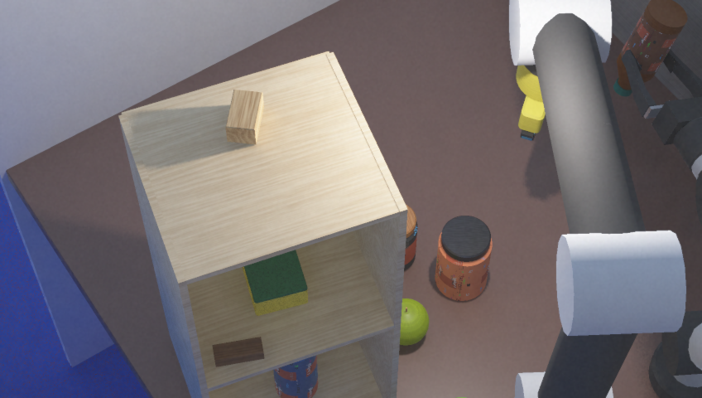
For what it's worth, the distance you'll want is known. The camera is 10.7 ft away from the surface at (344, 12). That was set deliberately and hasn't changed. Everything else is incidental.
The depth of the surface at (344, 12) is 10.7 ft.
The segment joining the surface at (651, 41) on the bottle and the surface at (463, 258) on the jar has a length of 2 ft.
